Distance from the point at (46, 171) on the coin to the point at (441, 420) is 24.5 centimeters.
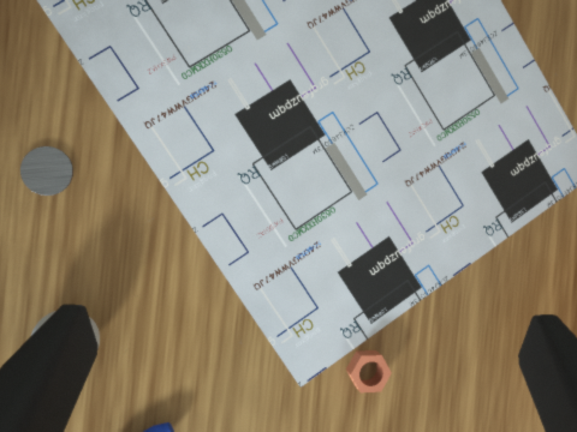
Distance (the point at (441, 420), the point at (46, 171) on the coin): 24.5 centimeters
